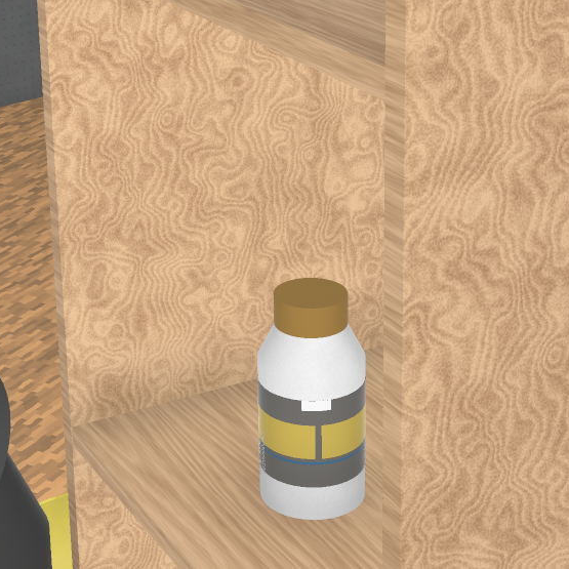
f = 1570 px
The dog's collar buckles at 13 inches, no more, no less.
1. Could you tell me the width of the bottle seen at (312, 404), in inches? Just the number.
1.7
